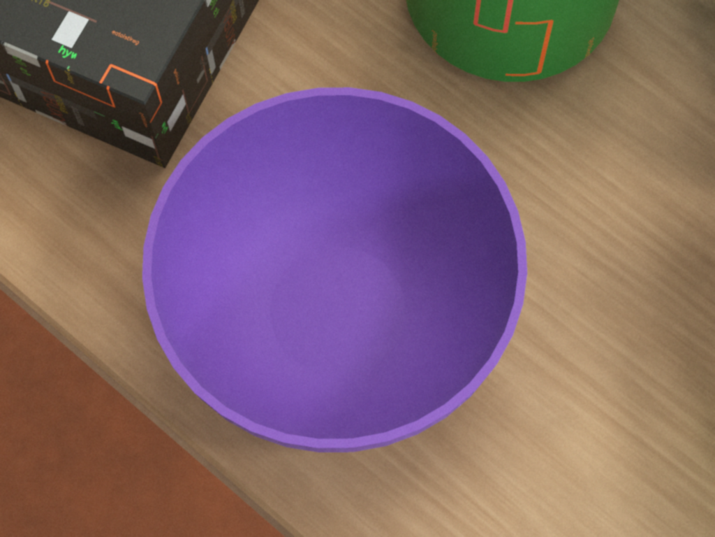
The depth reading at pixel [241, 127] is 0.51 meters.
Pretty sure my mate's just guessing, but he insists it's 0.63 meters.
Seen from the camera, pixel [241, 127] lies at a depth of 0.51 meters.
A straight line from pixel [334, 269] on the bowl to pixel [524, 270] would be 0.09 meters long.
